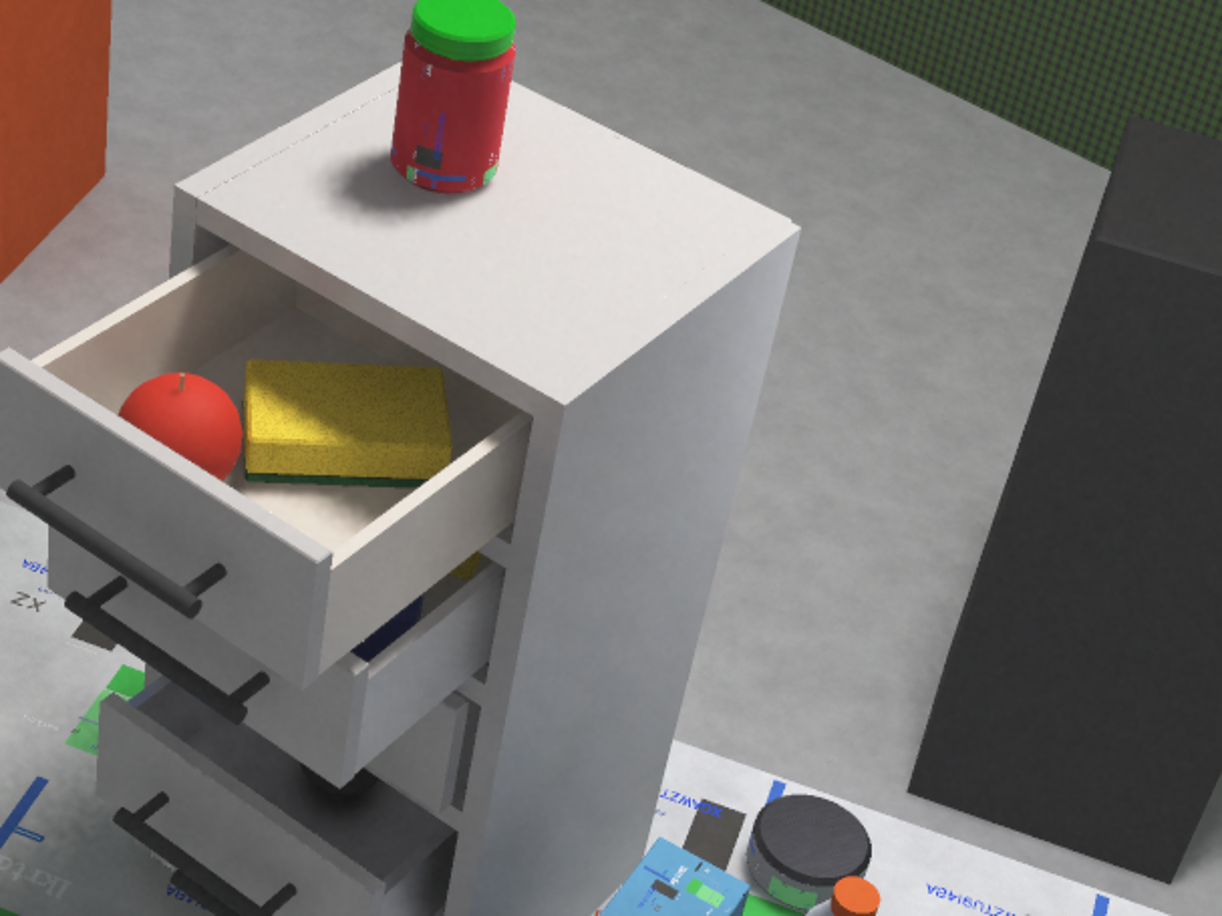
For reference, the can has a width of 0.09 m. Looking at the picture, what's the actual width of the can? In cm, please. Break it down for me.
Real span = 9.0 cm, as given
No estimate is needed, so the answer is 9.0 cm.
